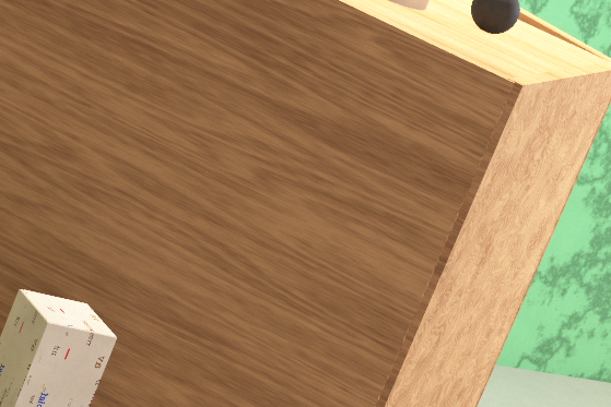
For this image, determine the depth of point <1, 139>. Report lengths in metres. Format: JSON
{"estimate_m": 2.47}
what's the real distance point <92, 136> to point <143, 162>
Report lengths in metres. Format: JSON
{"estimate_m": 0.05}
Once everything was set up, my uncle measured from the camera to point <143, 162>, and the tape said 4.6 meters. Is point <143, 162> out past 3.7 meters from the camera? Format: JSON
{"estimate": true}
